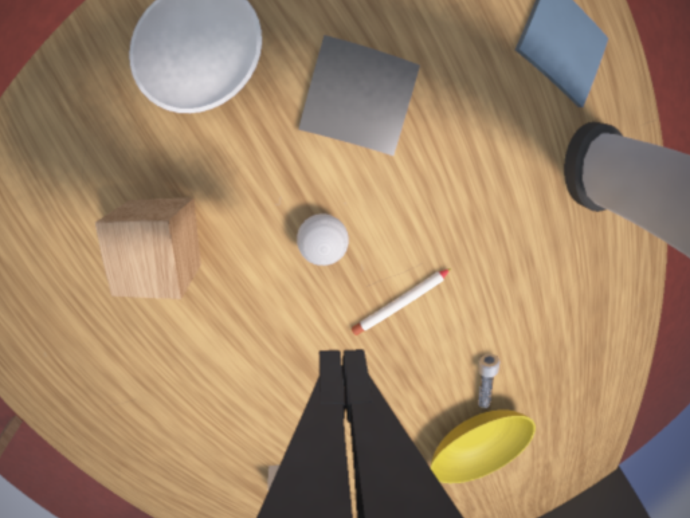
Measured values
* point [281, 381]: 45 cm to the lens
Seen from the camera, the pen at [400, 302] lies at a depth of 40.2 cm.
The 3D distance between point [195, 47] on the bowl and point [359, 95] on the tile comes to 16.7 cm.
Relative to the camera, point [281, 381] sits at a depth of 45 cm.
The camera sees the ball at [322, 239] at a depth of 31.7 cm.
